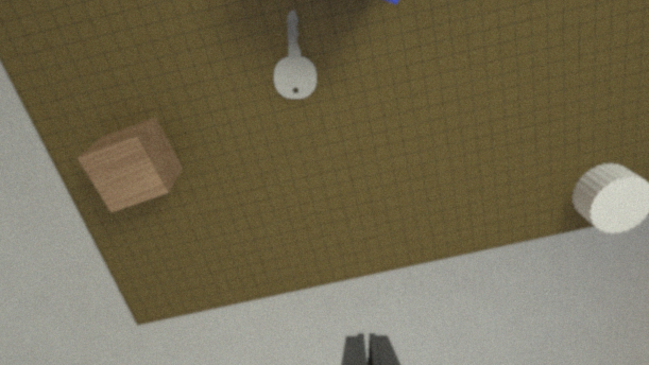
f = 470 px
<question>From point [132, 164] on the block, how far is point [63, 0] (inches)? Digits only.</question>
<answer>4.2</answer>
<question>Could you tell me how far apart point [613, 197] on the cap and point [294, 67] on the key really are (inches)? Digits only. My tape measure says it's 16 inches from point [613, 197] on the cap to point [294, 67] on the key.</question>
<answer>16</answer>
